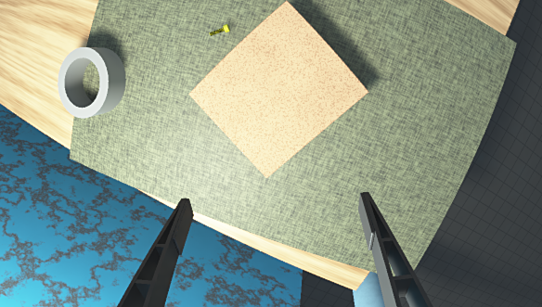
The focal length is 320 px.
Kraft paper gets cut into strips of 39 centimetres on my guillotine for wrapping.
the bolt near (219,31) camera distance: 41 centimetres
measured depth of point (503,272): 108 centimetres
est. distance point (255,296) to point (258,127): 54 centimetres
